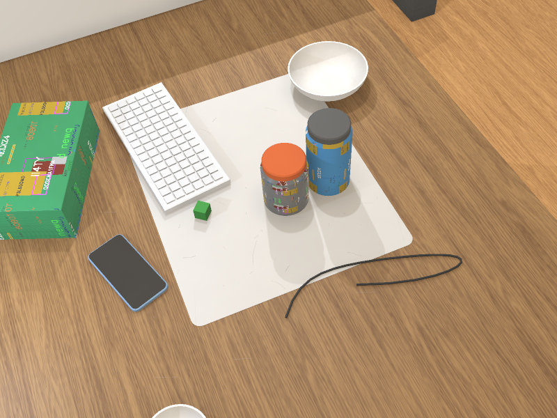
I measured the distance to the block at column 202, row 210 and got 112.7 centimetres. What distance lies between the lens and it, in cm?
112.7
